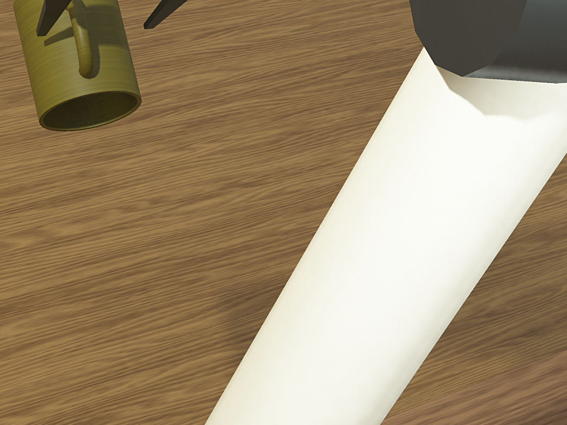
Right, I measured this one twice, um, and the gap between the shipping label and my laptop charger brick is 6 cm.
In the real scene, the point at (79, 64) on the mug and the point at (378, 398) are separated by 45 cm, point to point.
